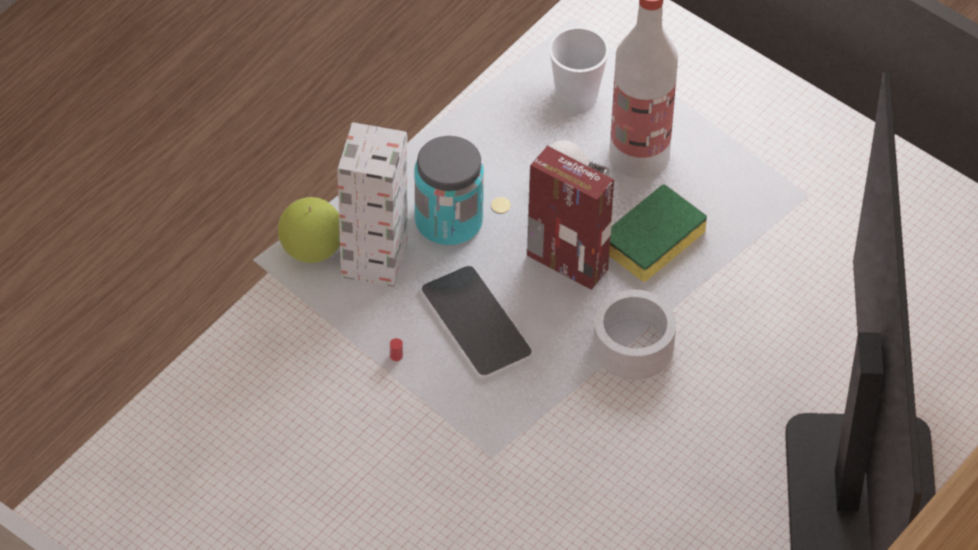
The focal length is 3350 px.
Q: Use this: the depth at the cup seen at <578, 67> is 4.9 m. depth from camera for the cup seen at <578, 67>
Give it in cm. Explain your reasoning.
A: Distance from the camera ~ 490.0 cm (your figure)
No estimate is needed, so the answer is 490.0 cm.
